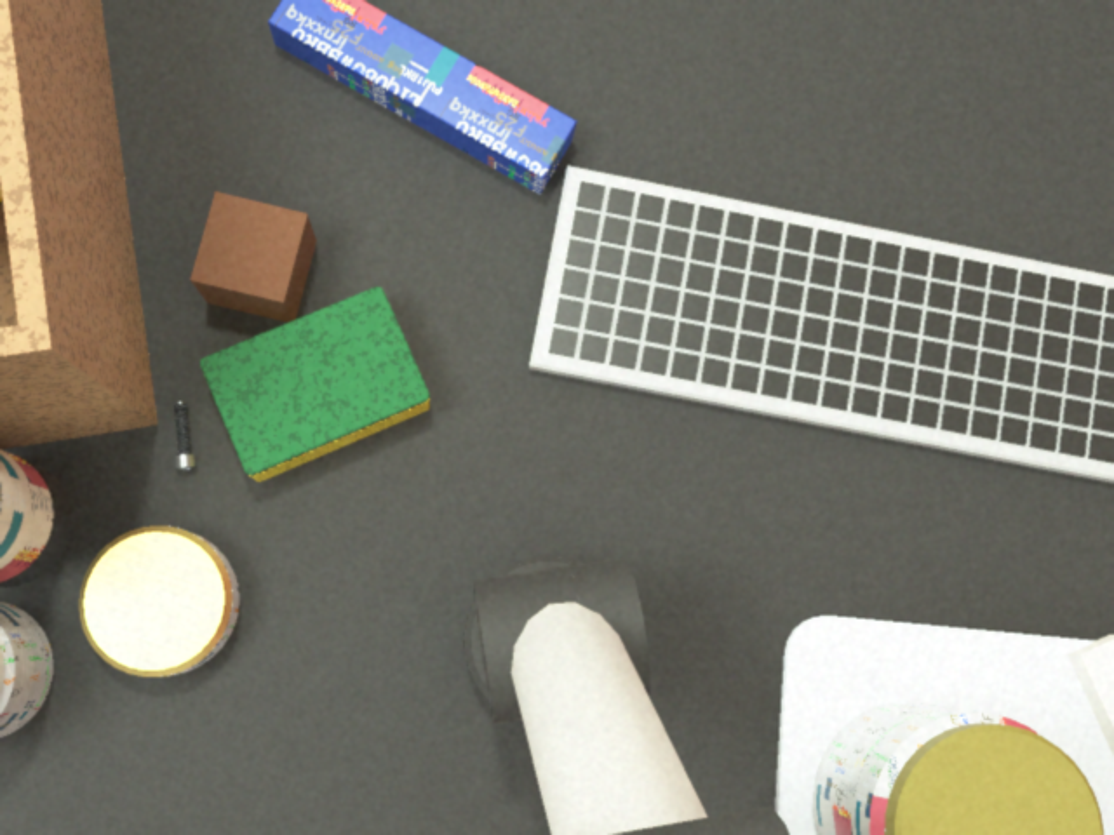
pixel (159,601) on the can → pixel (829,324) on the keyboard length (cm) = 43.3
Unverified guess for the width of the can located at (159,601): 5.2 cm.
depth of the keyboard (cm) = 83.8
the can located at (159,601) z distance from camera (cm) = 76
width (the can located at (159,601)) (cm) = 8.7
